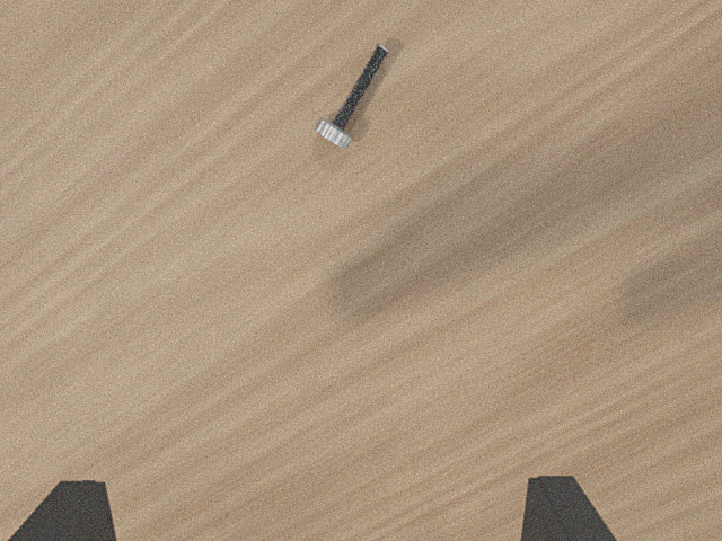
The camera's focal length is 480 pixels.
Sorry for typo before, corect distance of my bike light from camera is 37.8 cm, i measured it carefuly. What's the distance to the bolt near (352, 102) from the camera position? around 14.7 cm
